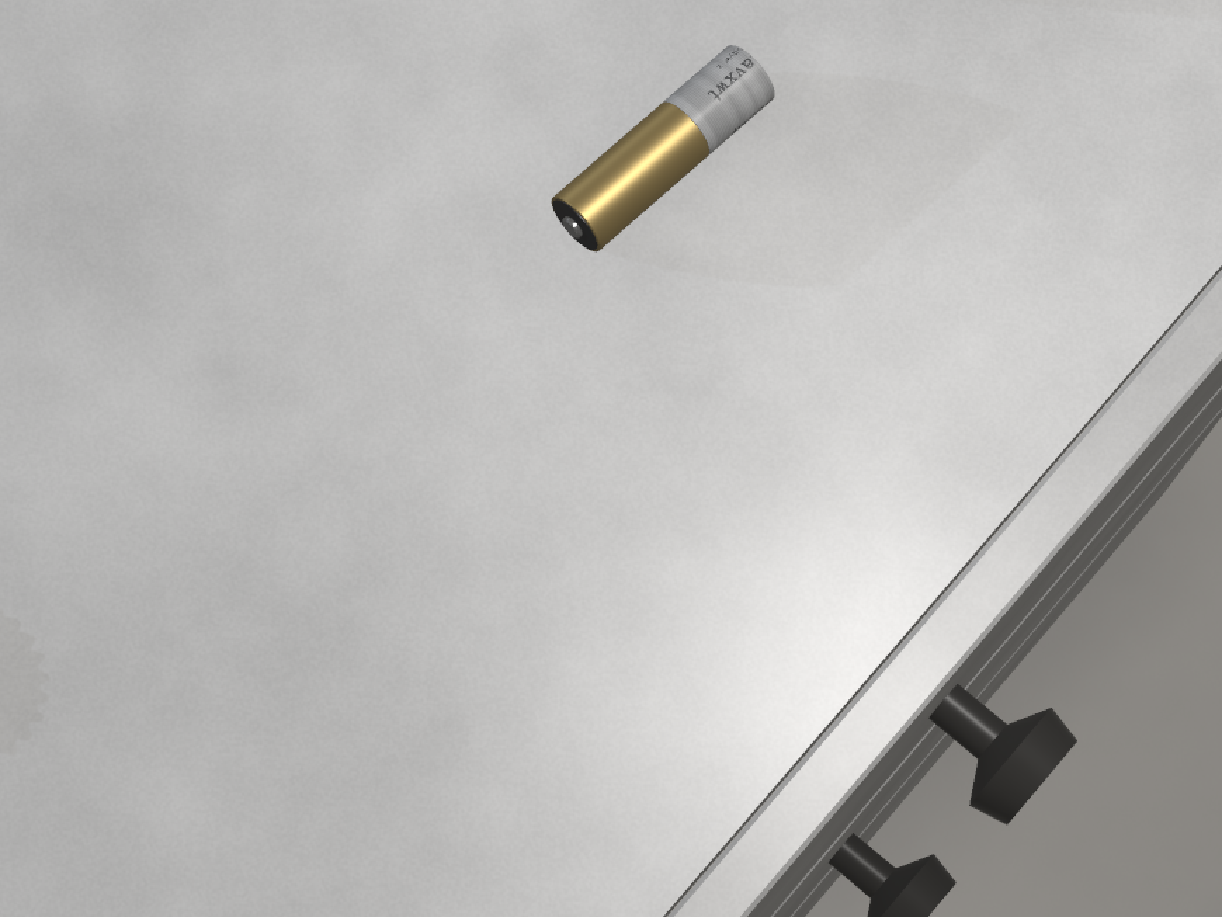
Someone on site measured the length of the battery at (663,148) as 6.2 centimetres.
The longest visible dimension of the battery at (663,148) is 6.2 centimetres.
